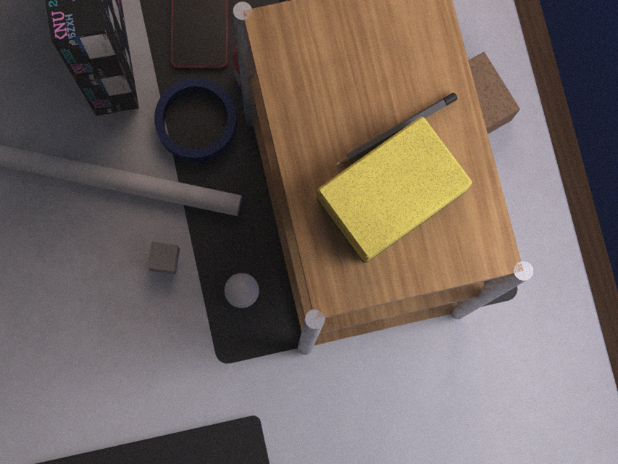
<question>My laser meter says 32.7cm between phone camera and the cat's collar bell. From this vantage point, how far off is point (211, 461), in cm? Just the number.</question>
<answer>135.1</answer>
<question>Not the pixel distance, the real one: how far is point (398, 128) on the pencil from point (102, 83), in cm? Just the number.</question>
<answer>41.4</answer>
